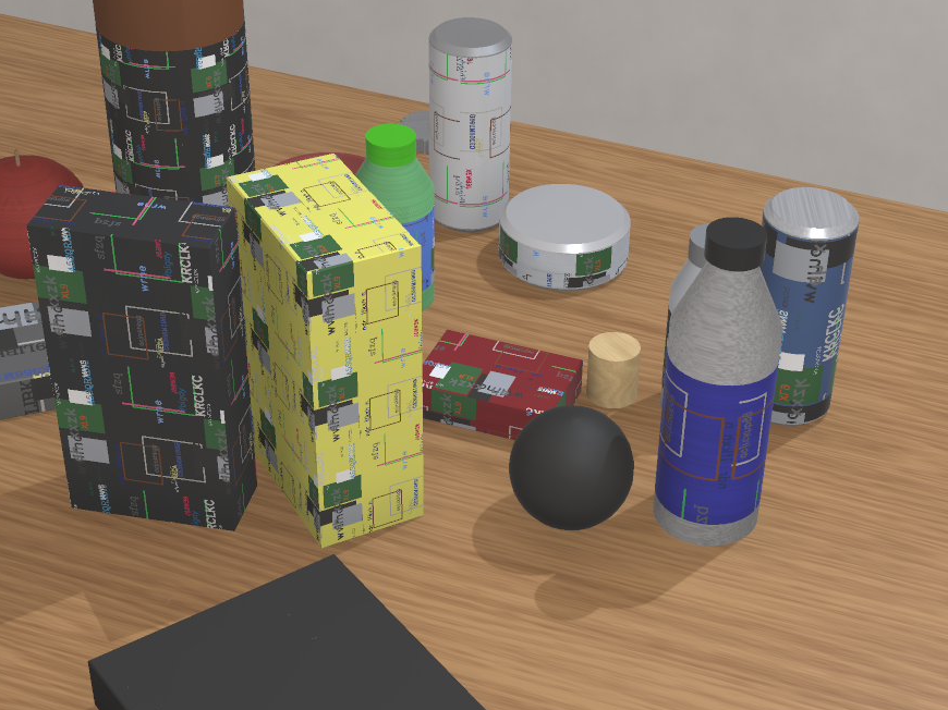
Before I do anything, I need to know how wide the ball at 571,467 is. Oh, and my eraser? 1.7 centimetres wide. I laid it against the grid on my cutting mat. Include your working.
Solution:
Depth ≈ 95.3 cm
Edges: (509, 467), (633, 467)
Span in the image = 633 − 509 = 124 px
Focal length ≈ 1820 px
Actual span = depth × span in the image ÷ focal length = 95.3 × 124 ÷ 1820 = 6.5 cm
